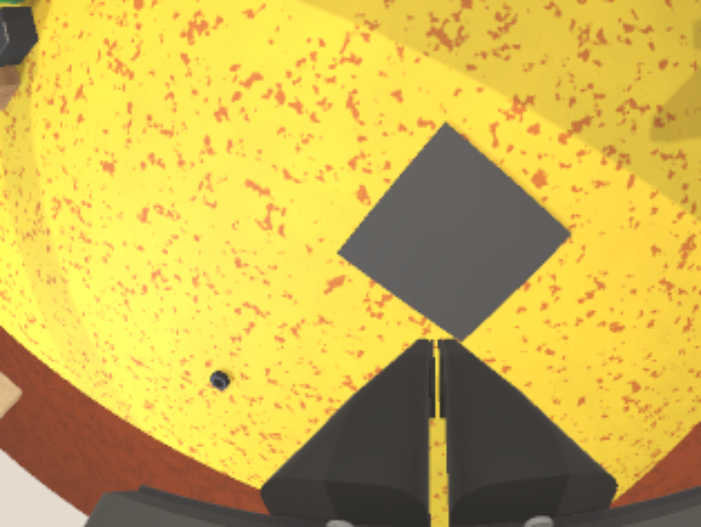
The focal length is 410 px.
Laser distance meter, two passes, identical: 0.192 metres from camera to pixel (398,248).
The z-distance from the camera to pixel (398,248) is 0.192 metres.
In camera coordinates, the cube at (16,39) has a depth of 0.166 metres.
